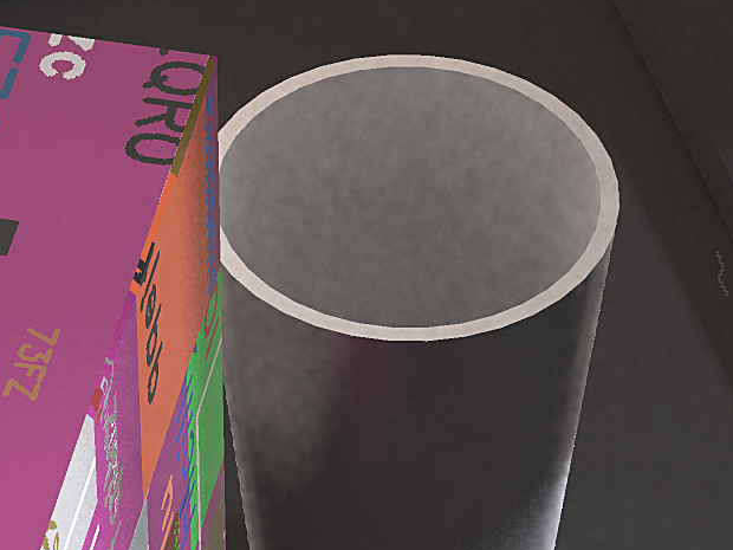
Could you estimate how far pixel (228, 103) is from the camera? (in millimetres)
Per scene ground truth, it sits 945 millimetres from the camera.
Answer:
945 millimetres
